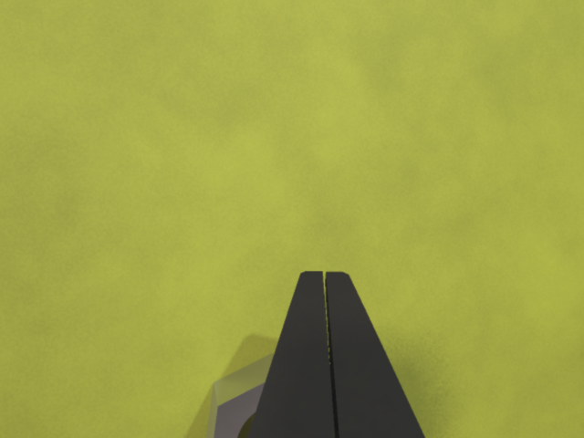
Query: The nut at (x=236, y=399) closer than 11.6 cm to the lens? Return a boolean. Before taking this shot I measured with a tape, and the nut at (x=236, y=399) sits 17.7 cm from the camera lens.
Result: false
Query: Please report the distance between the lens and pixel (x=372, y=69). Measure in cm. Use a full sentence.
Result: The camera is separated from pixel (x=372, y=69) by 22.4 cm.
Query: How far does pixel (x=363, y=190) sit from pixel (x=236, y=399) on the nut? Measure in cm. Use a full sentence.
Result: Measured in 3D, the distance from pixel (x=236, y=399) on the nut to pixel (x=363, y=190) is 11.5 cm.
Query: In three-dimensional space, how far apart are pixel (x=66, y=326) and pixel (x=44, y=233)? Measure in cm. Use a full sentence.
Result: The direct distance between pixel (x=66, y=326) and pixel (x=44, y=233) works out to 4.1 cm.
